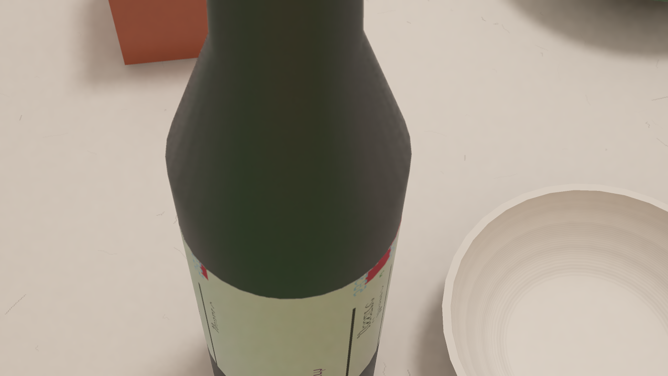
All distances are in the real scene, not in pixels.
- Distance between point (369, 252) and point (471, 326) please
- 12.5cm
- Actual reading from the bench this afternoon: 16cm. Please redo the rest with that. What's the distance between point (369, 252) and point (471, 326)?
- 16cm
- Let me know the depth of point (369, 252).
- 27.7cm
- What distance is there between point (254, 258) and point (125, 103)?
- 27.5cm
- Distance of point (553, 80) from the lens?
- 52.8cm
